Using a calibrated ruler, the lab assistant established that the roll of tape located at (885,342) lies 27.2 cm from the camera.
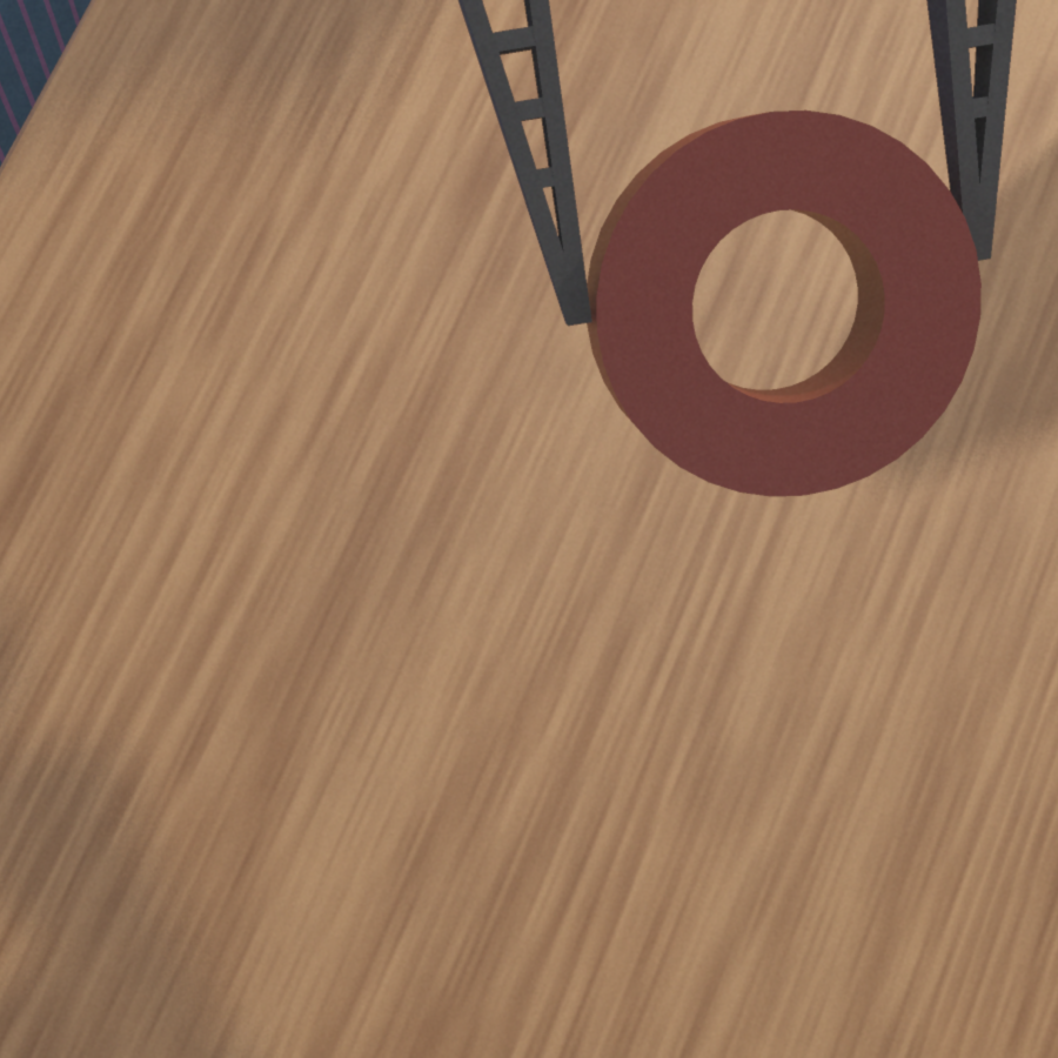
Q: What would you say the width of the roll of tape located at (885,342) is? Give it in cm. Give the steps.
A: Distance = 27.2 cm, as given
Edges: (590, 303), (979, 303)
Size in pixels = 979 - 590 = 389 px
Focal length: about 1840 px
Real size = distance * size in pixels / focal length = 27.2 * 389 / 1840 = 5.8 cm
